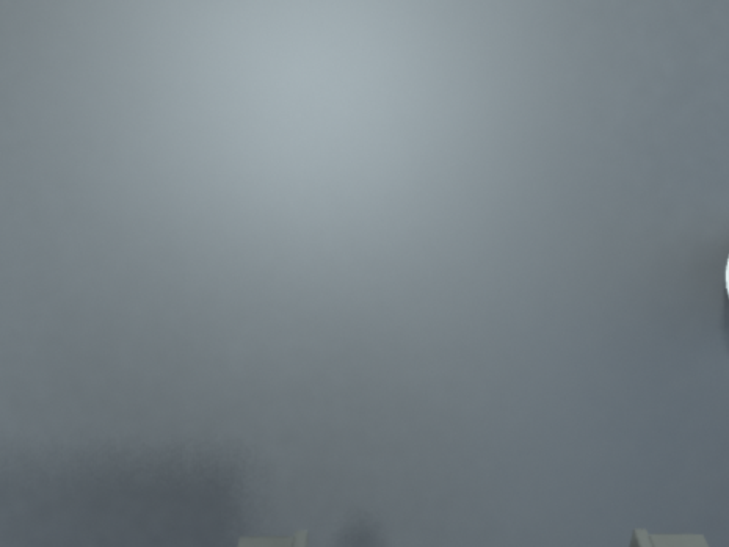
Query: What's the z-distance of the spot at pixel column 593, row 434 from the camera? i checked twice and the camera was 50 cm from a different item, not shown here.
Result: around 22.3 cm
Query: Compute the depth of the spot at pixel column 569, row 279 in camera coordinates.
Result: around 22.1 cm
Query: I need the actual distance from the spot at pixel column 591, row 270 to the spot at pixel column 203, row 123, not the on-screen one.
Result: around 12.1 cm
